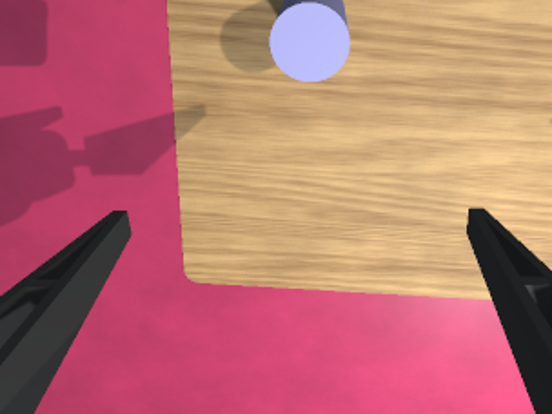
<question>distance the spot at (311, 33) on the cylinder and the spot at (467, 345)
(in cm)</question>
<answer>32.2</answer>
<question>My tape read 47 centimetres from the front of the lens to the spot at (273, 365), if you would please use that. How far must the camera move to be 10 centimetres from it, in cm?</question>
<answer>37</answer>
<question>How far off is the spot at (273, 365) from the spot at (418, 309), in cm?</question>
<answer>14</answer>
